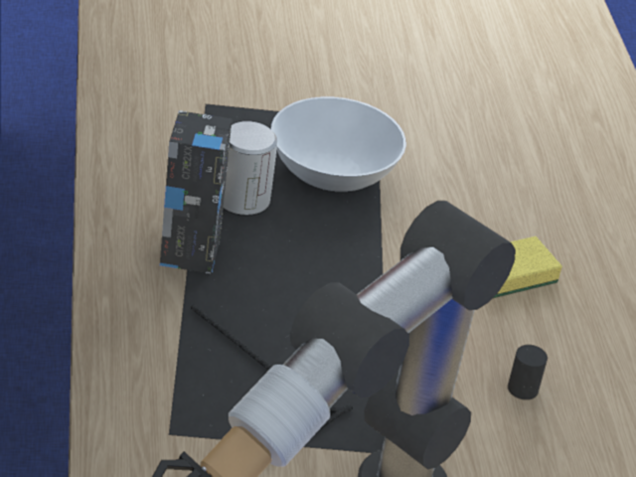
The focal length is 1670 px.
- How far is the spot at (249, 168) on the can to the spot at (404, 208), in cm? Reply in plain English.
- Approximately 25 cm.
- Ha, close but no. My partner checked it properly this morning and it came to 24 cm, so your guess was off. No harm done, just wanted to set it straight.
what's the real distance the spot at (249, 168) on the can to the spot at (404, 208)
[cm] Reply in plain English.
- 24 cm
